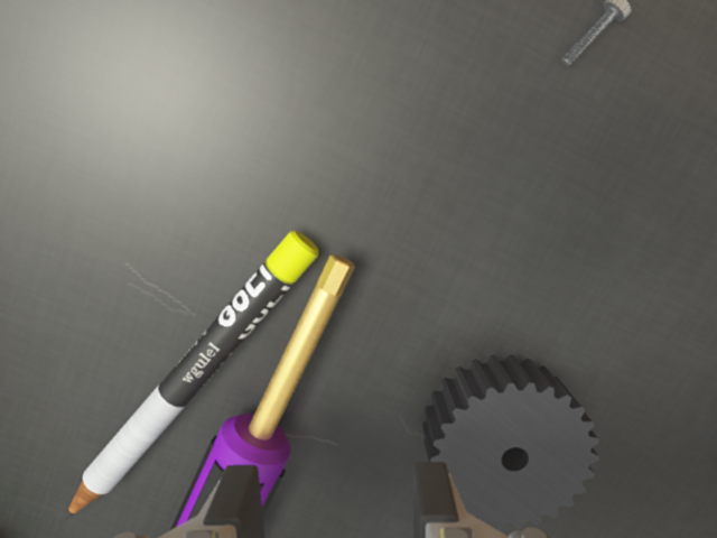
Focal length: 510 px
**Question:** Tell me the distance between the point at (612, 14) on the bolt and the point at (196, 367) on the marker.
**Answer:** 158 millimeters

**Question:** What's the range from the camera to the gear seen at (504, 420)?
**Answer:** 155 millimeters

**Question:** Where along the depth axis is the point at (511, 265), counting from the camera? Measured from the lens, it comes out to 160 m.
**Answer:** 160 m can't be right. It looks like about 164 millimeters.

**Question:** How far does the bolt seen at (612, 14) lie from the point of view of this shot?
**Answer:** 141 millimeters

